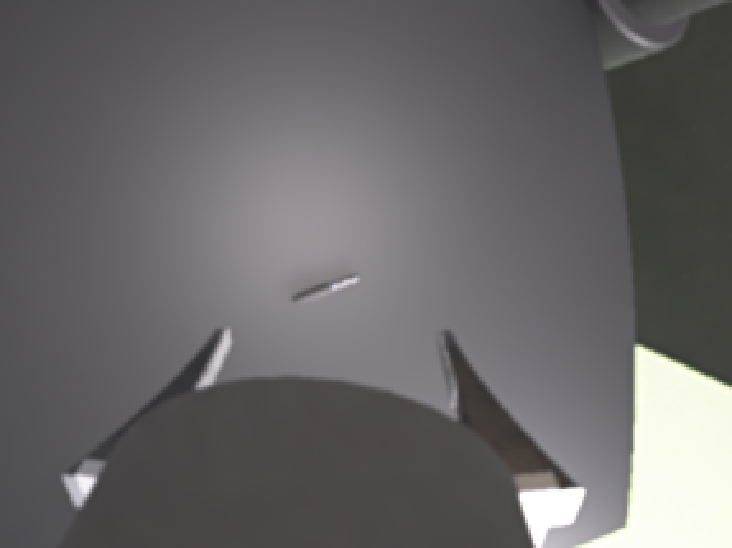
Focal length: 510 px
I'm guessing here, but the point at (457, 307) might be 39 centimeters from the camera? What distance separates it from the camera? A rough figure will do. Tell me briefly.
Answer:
Estimated at 32 centimeters.
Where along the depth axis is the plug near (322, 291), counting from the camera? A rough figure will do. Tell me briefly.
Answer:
Somewhere near 30 centimeters.
